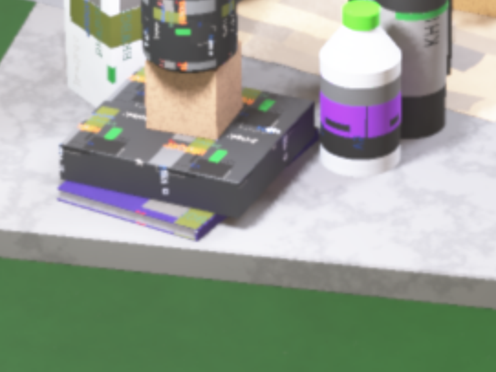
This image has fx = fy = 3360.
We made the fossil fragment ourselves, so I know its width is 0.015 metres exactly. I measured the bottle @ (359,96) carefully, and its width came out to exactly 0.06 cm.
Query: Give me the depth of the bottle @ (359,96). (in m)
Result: 2.68 metres.
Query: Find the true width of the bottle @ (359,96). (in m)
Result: That 0.06 cm doesn't fit this picture. I'd estimate 0.06 metres.
